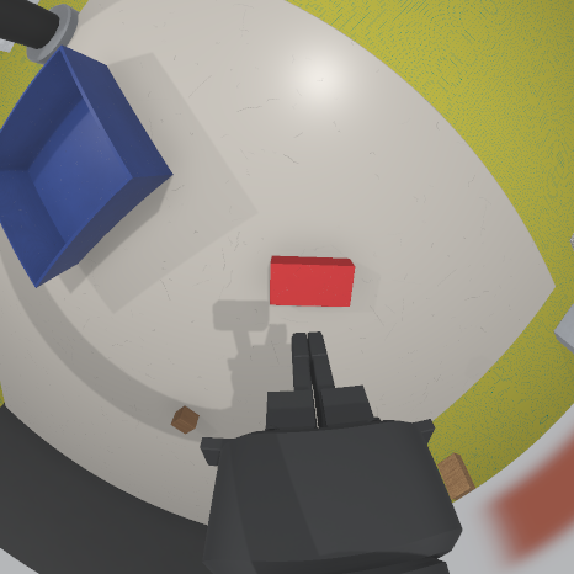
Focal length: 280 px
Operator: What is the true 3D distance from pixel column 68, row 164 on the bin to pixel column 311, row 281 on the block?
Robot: 32 cm
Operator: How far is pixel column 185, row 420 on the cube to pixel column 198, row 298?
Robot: 20 cm
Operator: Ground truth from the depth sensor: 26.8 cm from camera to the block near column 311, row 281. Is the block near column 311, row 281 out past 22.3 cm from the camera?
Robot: yes
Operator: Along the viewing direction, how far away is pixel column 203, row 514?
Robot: 59.3 cm
